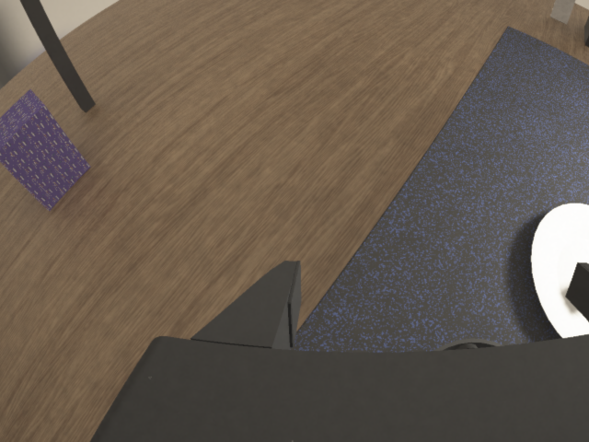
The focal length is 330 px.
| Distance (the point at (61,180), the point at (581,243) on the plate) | 185.8 cm |
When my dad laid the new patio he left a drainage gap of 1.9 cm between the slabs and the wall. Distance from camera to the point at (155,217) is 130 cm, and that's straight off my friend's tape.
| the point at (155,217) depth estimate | 130 cm |
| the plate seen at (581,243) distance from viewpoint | 27.9 cm |
